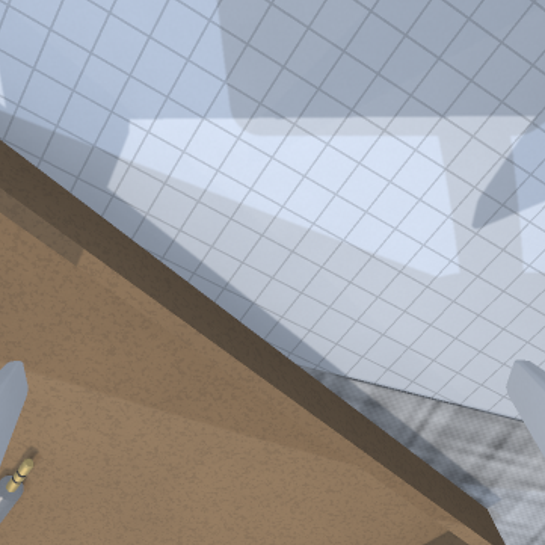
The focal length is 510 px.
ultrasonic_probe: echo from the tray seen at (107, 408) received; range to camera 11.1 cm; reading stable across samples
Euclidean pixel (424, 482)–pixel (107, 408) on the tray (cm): 7.3
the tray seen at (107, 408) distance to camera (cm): 11.1
